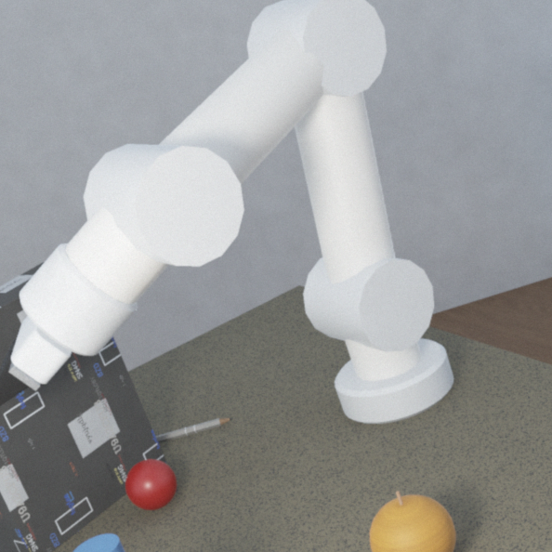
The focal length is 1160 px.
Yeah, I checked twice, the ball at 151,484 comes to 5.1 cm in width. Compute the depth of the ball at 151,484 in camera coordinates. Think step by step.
True size = 5.1 cm (as stated)
Edge pixels: (125, 484), (176, 484)
Size in the image = 176 - 125 = 51 px
Depth = focal length × true size / size in the image = 1160 × 5.1 / 51 = 116.0 cm
